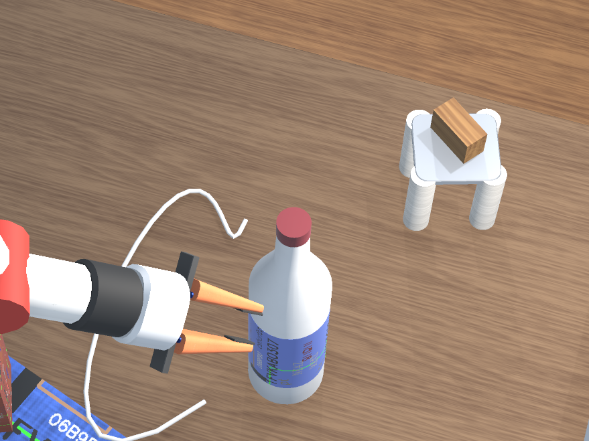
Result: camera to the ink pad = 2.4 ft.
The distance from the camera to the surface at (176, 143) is 6 ft.
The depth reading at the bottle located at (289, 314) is 5 ft.
